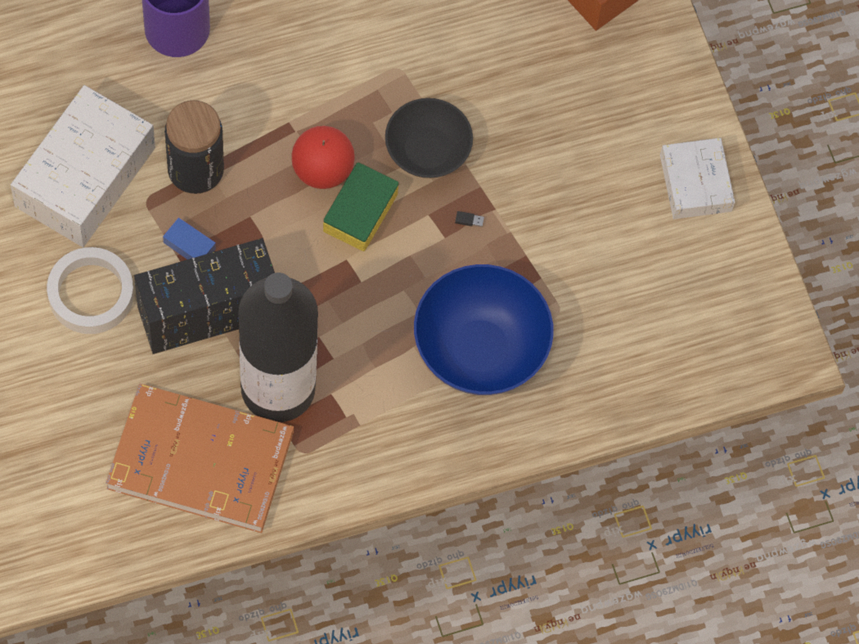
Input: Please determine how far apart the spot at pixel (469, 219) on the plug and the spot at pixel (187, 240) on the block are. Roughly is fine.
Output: About 34 cm.
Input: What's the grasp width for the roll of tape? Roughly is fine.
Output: About 10 cm.
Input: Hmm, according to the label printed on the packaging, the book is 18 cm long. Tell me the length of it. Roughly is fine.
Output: 18 cm.
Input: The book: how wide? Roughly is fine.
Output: About 13 cm.
